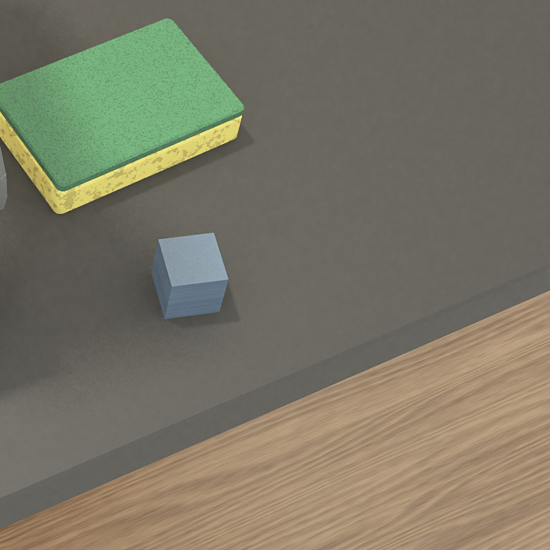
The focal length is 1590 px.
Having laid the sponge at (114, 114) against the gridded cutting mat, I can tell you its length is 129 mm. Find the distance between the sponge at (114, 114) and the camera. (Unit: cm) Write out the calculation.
Physical span: about 12.9 cm (given)
Endpoints: (14, 156), (213, 69)
Span in pixels = sqrt((213 - 14)^2 + (156 - 69)^2) = 217 px
Depth = focal length * physical span / span in pixels = 1590 * 12.9 / 217 = 94.5 cm
